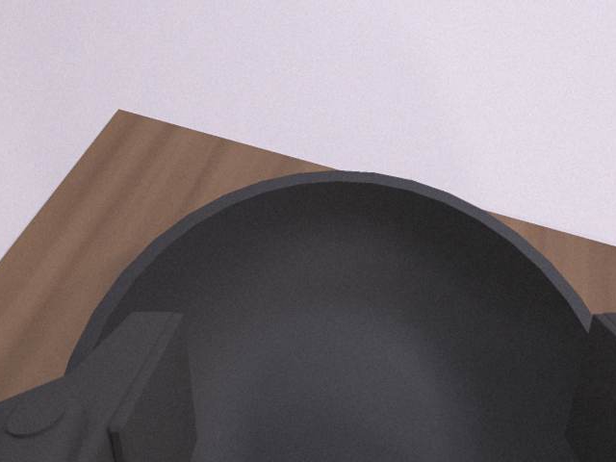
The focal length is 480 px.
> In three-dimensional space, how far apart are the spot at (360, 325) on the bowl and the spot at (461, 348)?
About 2.3 centimetres.
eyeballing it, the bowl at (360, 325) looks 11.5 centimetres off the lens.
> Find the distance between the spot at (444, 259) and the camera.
Close to 10.6 centimetres.
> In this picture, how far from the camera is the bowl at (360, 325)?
11 centimetres from the camera.
